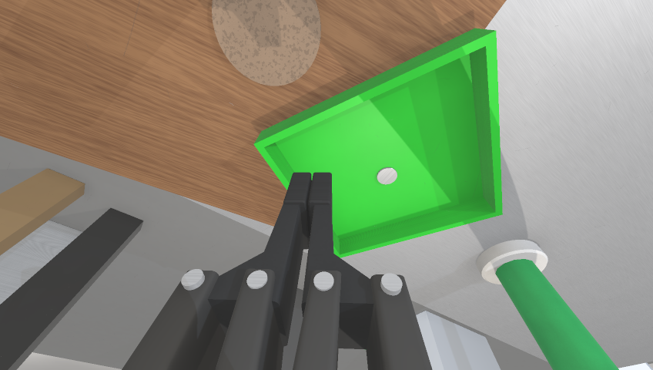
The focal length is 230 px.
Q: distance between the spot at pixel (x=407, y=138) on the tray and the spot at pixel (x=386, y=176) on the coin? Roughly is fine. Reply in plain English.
Approximately 5 centimetres.

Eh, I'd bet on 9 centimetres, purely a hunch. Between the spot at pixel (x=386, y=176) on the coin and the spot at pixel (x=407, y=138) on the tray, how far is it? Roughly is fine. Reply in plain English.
Around 5 centimetres.

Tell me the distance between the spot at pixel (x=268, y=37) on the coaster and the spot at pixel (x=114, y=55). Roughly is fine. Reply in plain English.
Close to 14 centimetres.

